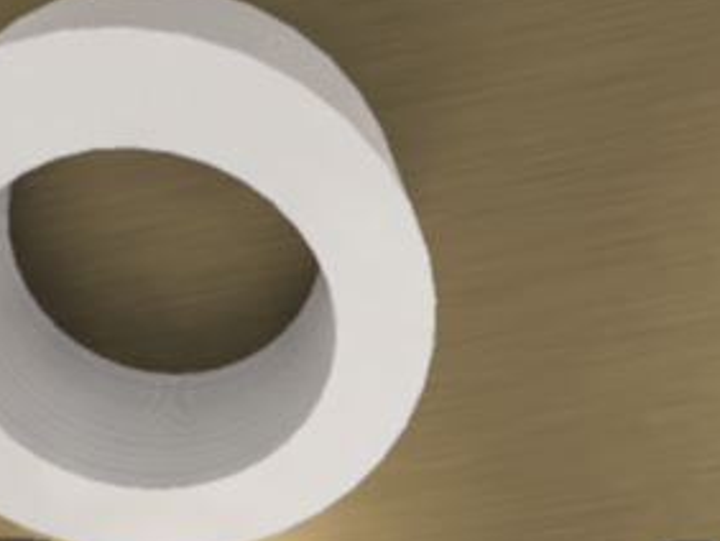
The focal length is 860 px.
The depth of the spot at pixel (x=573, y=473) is 25.1 cm.
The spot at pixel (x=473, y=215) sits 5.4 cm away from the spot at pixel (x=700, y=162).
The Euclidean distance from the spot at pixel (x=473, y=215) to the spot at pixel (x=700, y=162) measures 5.4 cm.
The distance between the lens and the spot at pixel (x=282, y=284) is 21.8 cm.
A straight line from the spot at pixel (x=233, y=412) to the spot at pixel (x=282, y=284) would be 3.5 cm long.
